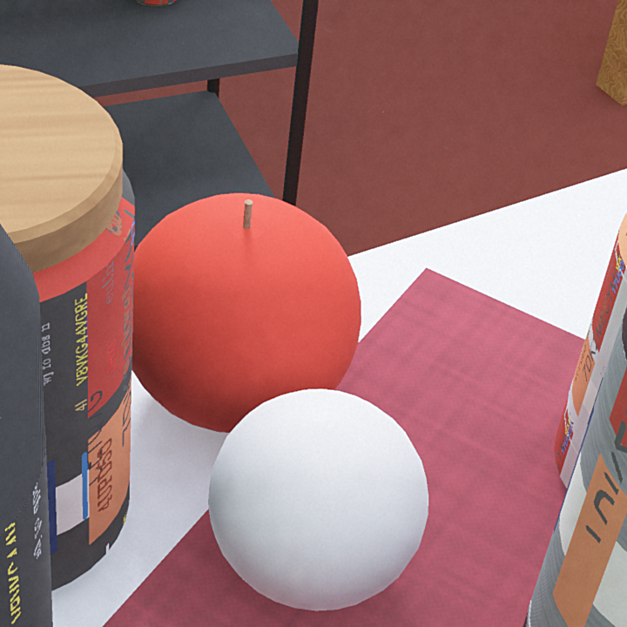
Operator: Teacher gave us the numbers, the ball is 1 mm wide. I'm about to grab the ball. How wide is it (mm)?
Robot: It looks closer to 64 mm, so I'd double-check that 1 mm.
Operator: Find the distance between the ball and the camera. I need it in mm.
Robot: 417 mm
